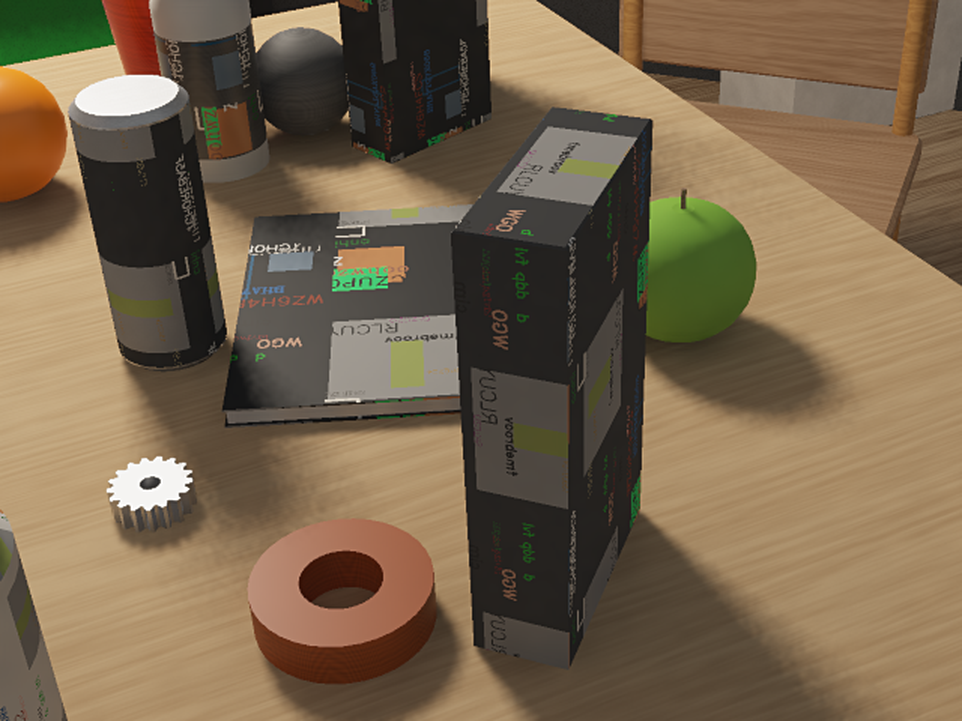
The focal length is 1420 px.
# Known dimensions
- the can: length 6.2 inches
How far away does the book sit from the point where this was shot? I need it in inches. about 31.3 inches
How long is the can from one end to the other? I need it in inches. 6.2 inches
